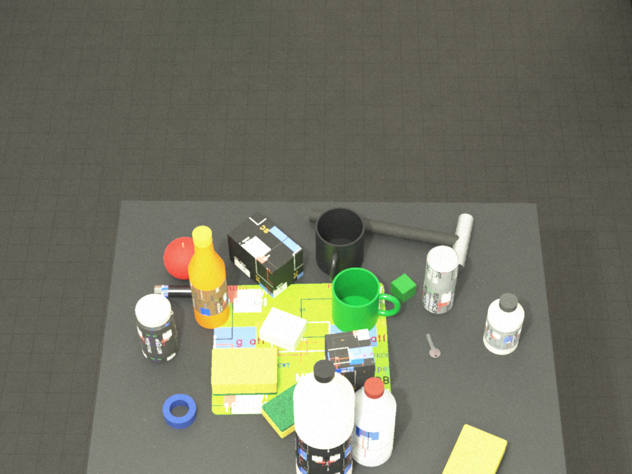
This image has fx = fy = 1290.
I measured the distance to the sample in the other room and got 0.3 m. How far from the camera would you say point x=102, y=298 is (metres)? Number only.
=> 3.24
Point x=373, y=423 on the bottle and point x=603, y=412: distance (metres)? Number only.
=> 1.26
